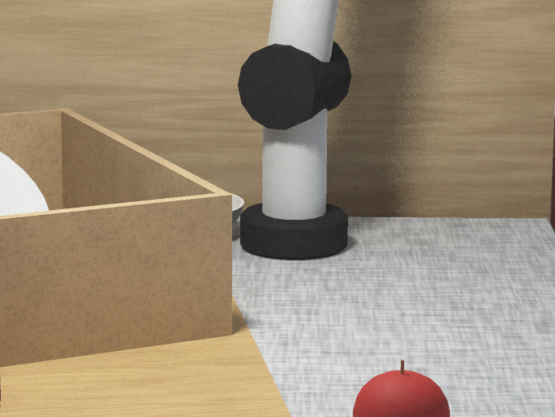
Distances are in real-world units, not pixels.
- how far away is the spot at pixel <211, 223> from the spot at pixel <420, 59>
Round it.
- 0.5 m.
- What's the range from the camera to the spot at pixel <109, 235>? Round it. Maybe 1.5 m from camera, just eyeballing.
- 1.6 m.
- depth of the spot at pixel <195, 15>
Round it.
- 2 m.
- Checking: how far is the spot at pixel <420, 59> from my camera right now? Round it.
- 2.1 m.
